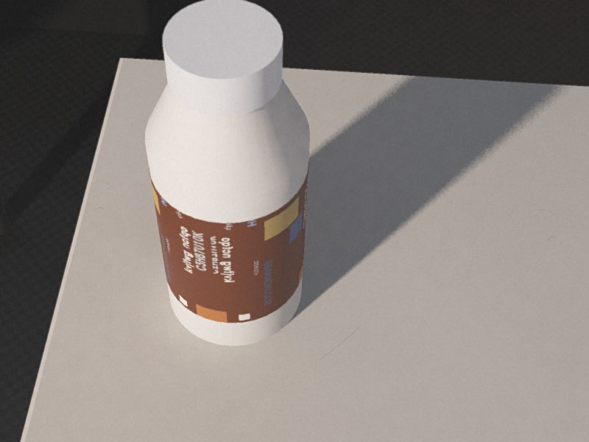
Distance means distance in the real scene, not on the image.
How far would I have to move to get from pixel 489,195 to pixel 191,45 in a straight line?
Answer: approximately 16.1 centimetres
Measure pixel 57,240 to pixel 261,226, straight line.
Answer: approximately 89 centimetres
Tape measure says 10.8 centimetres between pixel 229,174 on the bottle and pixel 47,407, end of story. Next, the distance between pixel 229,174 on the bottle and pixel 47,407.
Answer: 10.8 centimetres
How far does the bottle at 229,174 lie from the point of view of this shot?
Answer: approximately 23.9 centimetres
